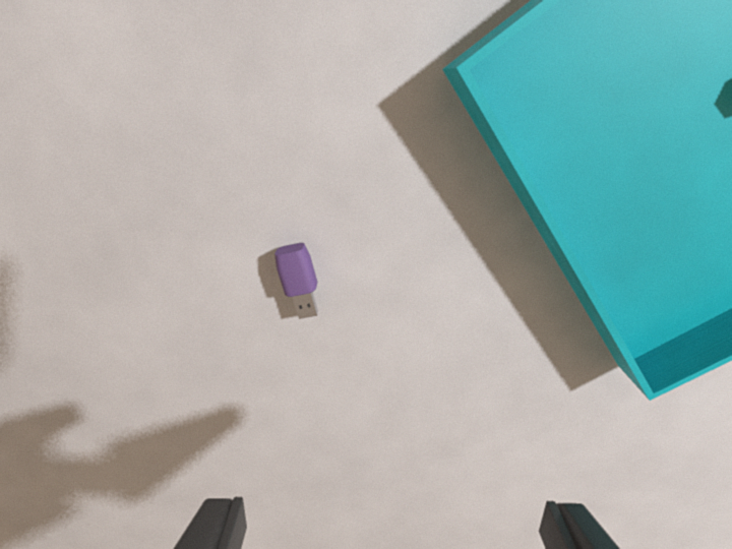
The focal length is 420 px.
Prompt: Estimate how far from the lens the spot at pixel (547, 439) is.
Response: Around 22.2 centimeters.

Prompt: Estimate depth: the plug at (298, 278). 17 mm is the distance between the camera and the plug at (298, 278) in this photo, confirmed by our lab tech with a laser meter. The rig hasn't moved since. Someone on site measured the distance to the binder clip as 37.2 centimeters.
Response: That 17 mm doesn't fit this picture. I'd estimate 16.7 centimeters.

